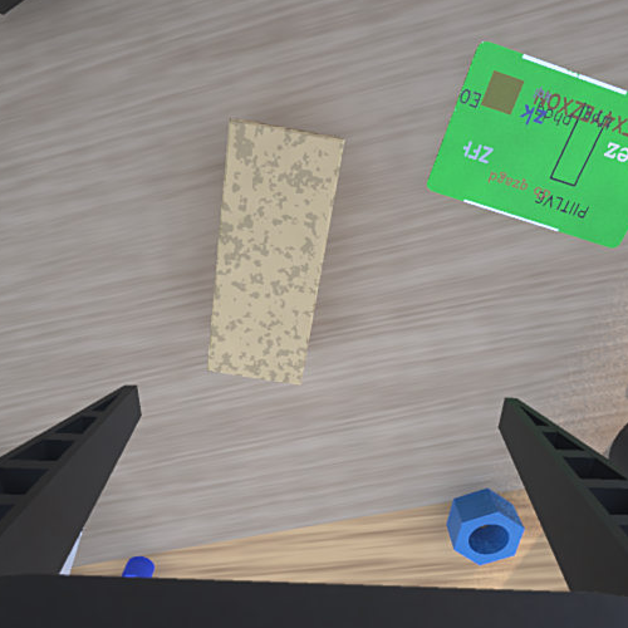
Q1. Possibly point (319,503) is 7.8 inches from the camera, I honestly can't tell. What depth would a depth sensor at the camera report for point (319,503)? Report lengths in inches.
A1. 9.8

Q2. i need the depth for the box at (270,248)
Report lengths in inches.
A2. 6.6

